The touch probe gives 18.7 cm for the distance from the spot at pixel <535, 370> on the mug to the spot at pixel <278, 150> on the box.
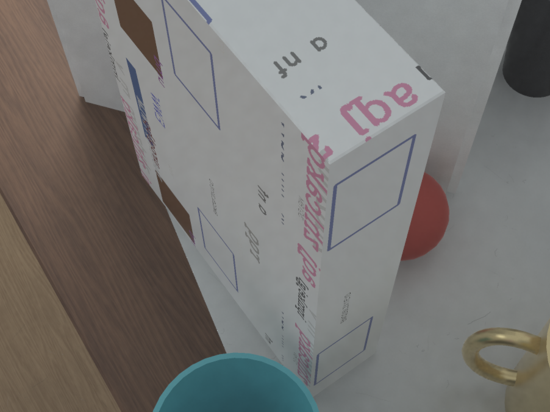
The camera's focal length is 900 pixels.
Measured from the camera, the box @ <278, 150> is 28.8 cm away.
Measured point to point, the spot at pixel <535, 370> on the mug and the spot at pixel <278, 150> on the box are 18.7 cm apart.
